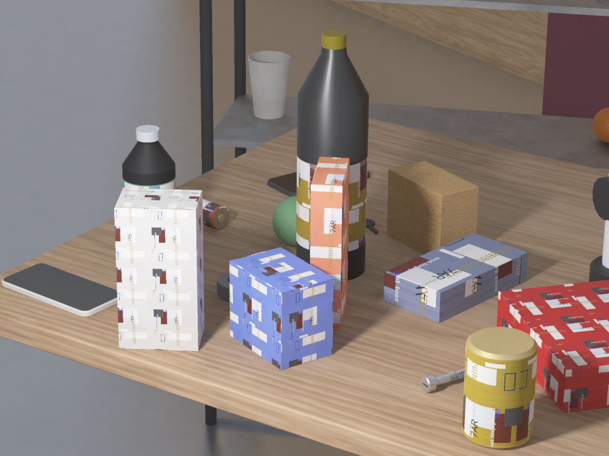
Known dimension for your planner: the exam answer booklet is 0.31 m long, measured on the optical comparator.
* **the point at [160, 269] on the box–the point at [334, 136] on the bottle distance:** 0.3 m
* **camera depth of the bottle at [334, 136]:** 2.2 m
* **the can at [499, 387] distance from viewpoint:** 1.9 m
